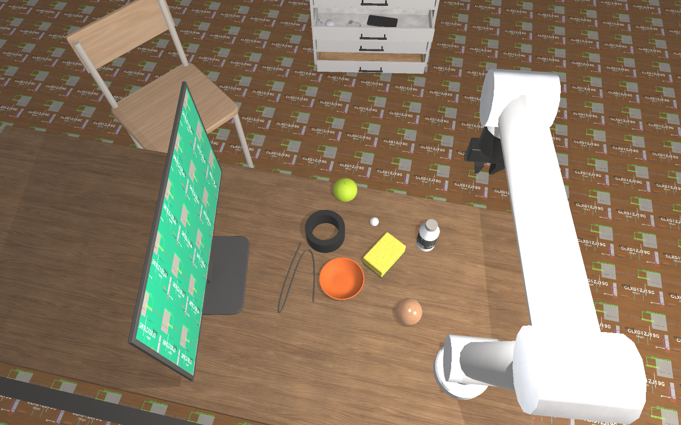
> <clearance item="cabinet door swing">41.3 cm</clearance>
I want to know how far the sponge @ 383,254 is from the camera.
123.8 cm.
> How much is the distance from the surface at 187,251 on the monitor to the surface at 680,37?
335.9 cm.
